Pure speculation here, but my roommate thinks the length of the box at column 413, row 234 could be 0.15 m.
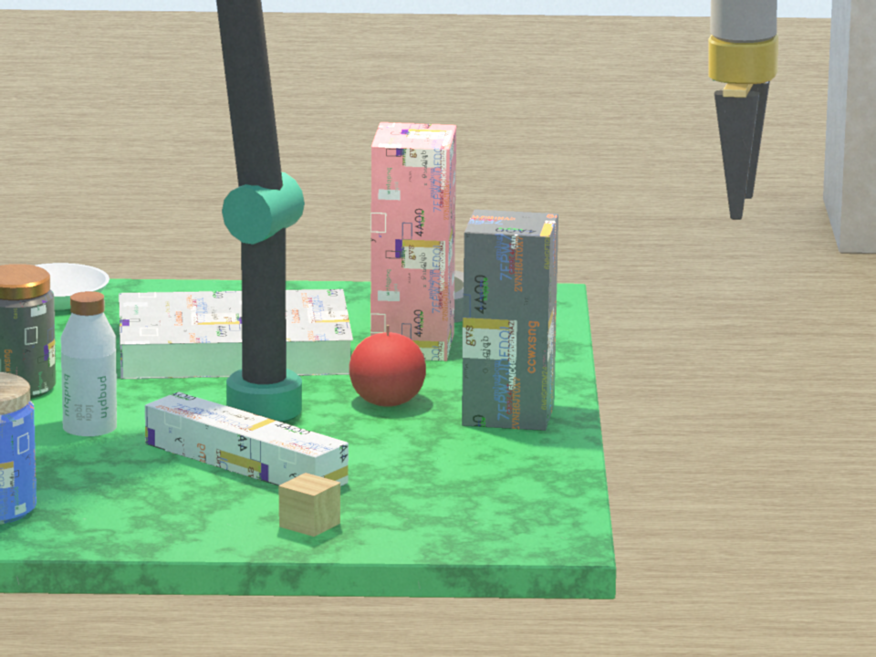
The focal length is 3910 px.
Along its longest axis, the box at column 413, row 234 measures 0.2 m.
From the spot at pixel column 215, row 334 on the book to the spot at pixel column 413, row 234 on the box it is 0.21 m.
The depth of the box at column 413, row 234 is 3.65 m.
